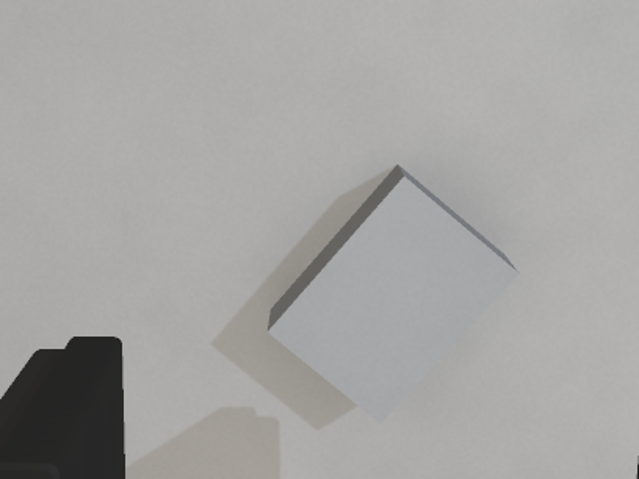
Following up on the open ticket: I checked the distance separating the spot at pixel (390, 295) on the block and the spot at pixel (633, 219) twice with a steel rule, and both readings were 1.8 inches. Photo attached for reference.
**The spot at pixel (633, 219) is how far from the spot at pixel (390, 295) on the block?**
1.8 inches

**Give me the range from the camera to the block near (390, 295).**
approx. 6.4 inches

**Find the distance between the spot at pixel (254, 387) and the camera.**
approx. 7 inches

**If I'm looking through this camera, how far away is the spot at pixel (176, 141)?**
approx. 6.6 inches

